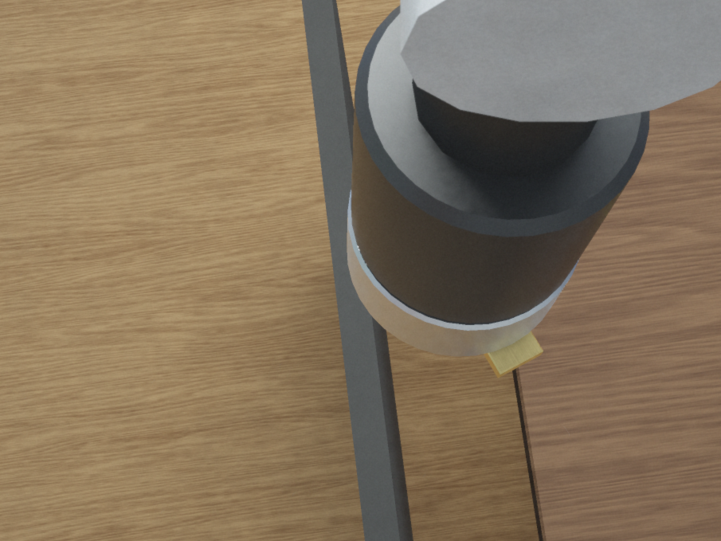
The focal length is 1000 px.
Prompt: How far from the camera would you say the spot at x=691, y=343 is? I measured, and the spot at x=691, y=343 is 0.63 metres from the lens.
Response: 0.63 metres.

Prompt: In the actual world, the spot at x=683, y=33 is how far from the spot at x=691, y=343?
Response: 0.527 metres.

